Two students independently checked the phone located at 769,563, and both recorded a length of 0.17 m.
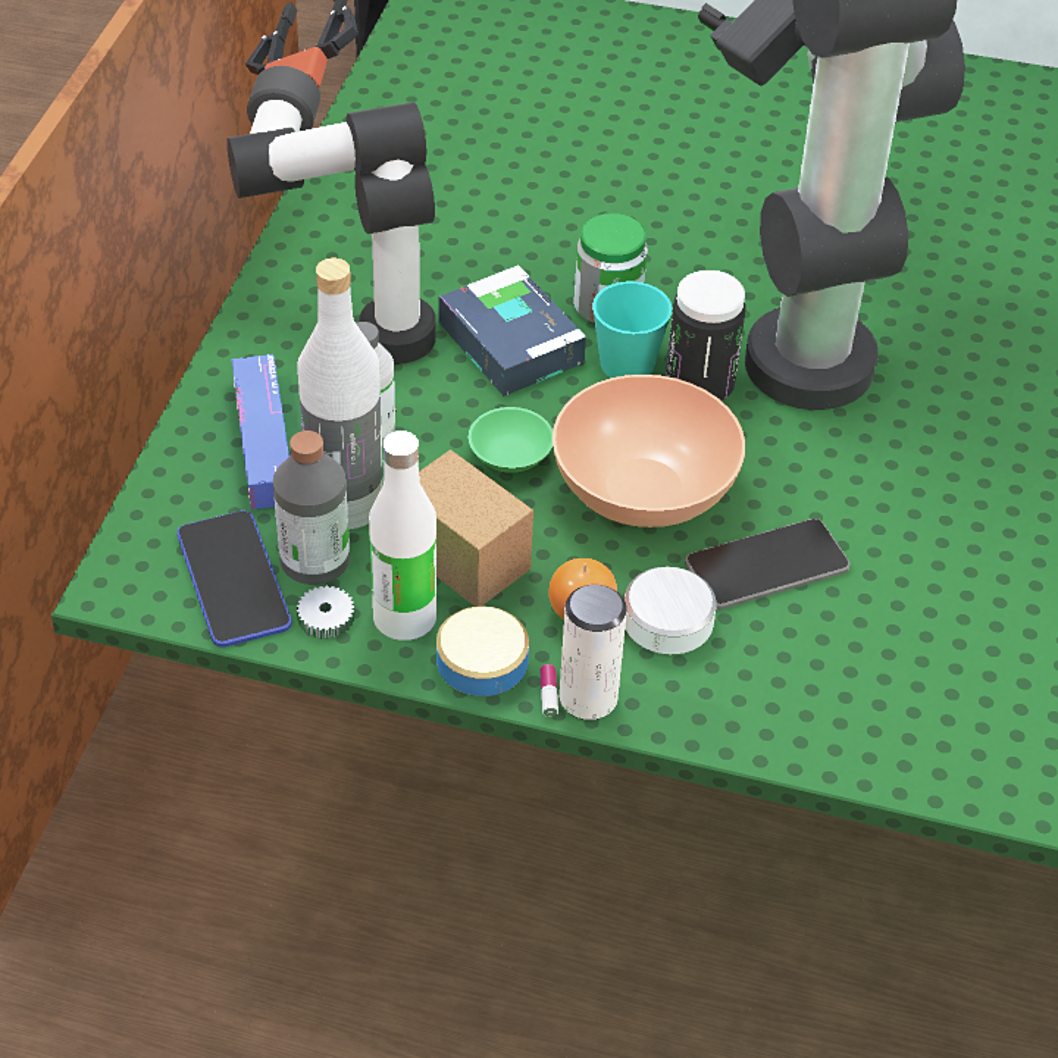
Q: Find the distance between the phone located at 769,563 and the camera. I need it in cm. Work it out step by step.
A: Actual size ≈ 17.0 cm (given)
Endpoints: (705, 581), (836, 543)
Size in pixels = sqrt((836 - 705)^2 + (581 - 543)^2) = 136 px
Focal length ≈ 2020 px
Depth = focal length * actual size / size in pixels = 2020 * 17.0 / 136 = 252.5 cm
